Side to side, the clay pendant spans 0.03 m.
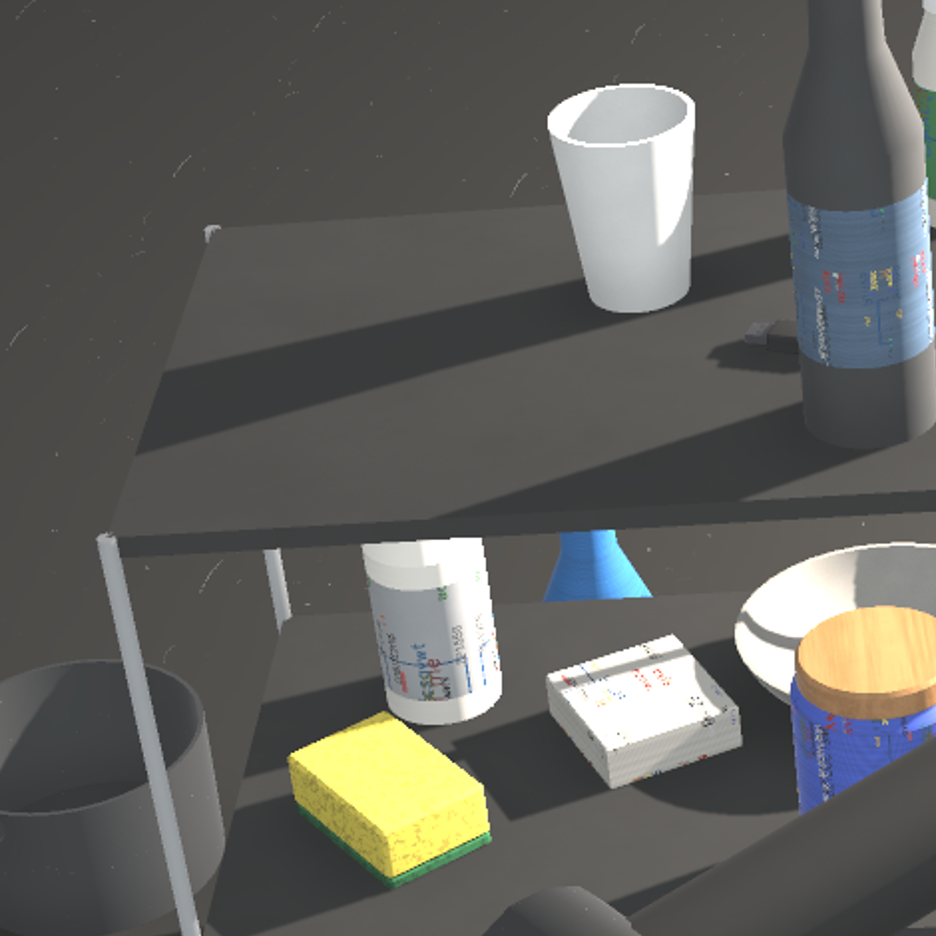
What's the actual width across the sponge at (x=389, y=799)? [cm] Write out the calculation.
Distance from the camera: about 171.1 cm
Endpoints: (344, 851), (432, 747)
Span in pixels = sqrt((432 - 344)^2 + (851 - 747)^2) = 136 px
Focal length: about 3450 px
Real span = distance from the camera * span in pixels / focal length = 171.1 * 136 / 3450 = 6.7 cm
